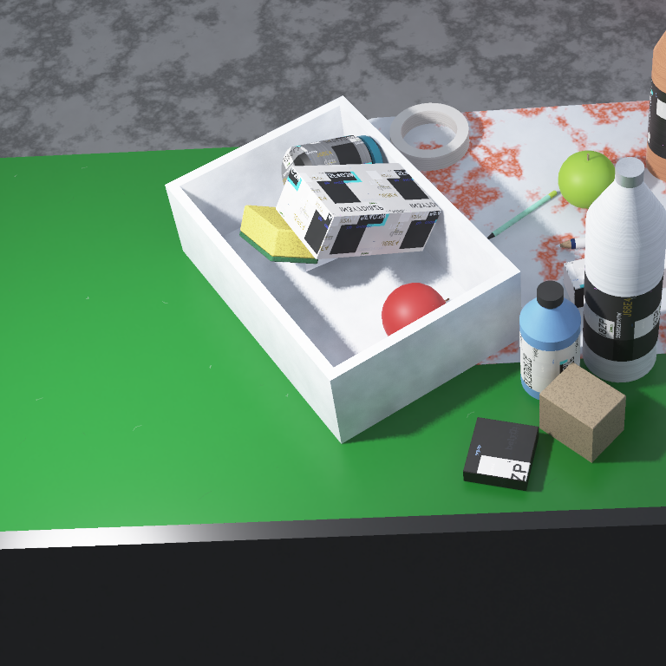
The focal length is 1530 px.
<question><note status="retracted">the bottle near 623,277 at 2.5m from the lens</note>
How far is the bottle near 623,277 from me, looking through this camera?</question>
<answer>About 1.7m from the camera.</answer>
